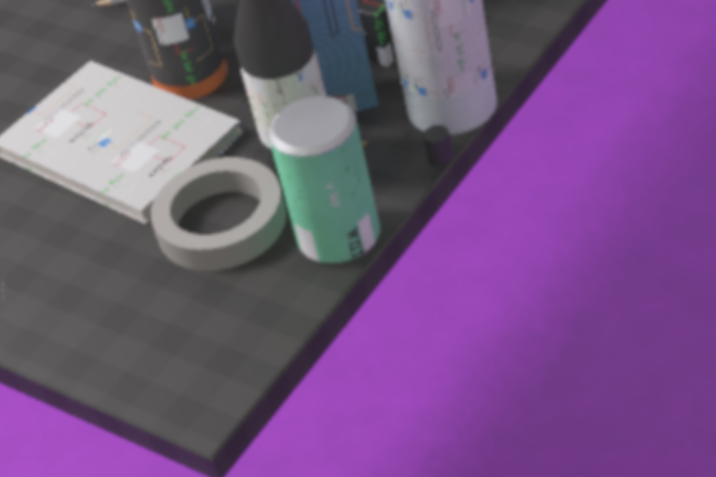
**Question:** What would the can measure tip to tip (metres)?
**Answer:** 0.13 m

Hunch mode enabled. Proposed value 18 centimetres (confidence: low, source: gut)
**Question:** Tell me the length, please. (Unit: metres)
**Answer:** 0.13 m

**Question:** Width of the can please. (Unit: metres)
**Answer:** 0.06 m

